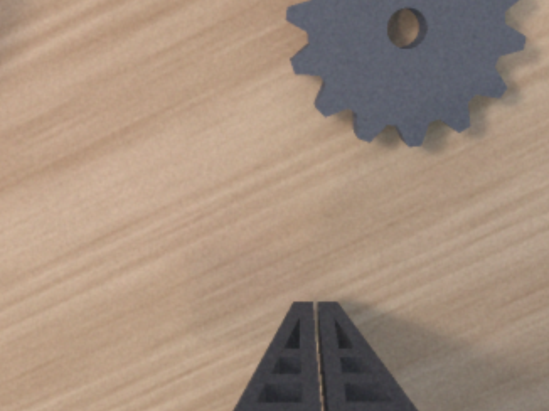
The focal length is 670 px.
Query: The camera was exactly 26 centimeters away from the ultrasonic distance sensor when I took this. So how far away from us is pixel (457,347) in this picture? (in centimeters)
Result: around 14.7cm
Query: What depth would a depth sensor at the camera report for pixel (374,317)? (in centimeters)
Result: around 14.5cm
